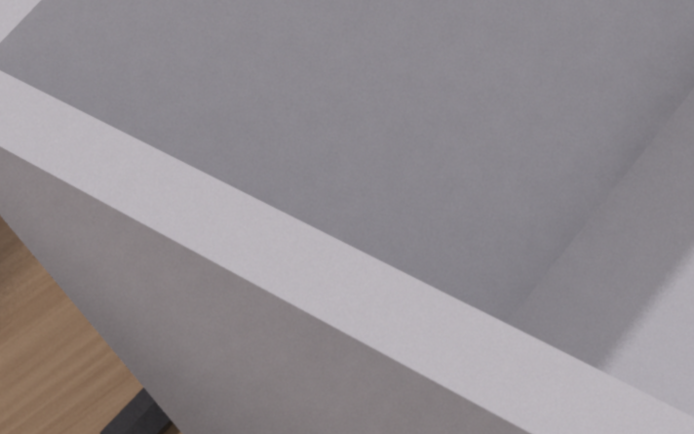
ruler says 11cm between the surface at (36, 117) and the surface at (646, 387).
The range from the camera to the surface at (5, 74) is 19.3cm.
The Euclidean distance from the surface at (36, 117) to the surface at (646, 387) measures 11cm.
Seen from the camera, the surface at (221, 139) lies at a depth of 22.4cm.
